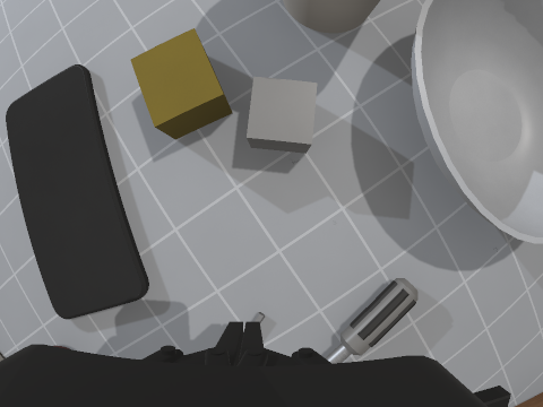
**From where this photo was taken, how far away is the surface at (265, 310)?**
Roughly 0.177 metres

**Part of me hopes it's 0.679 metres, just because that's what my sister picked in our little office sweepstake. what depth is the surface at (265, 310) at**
Roughly 0.177 metres

